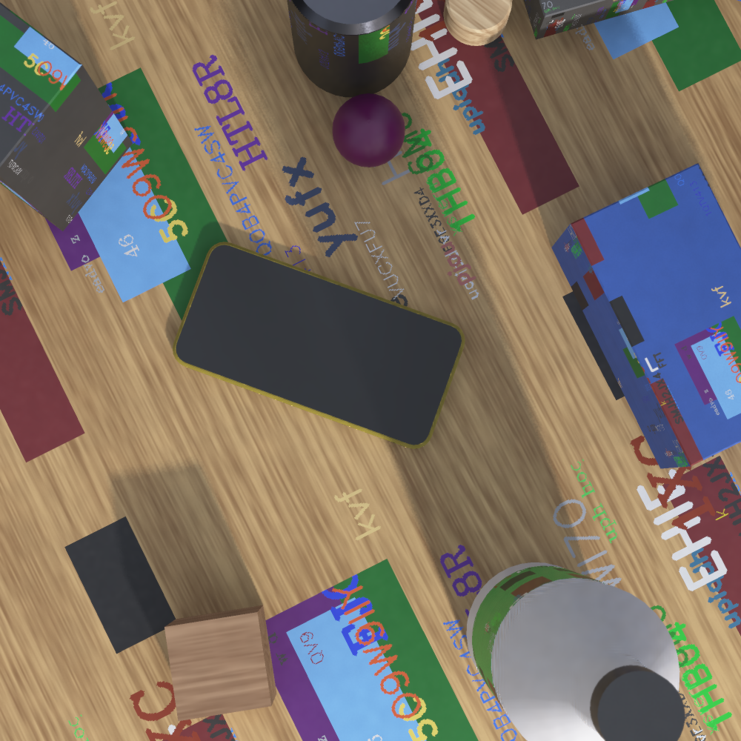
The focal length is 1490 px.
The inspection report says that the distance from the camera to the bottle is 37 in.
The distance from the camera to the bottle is 37 in.
